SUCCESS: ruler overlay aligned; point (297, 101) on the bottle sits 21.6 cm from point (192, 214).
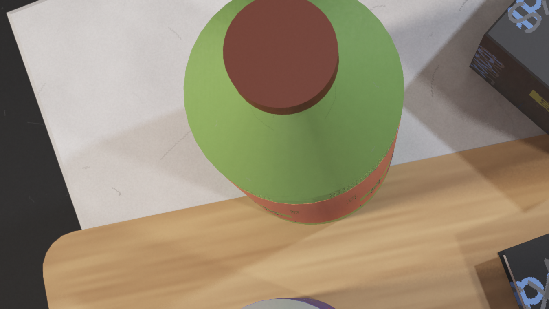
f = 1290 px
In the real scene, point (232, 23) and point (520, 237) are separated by 23.5 cm, point to point.
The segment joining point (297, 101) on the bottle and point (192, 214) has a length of 21.6 cm.
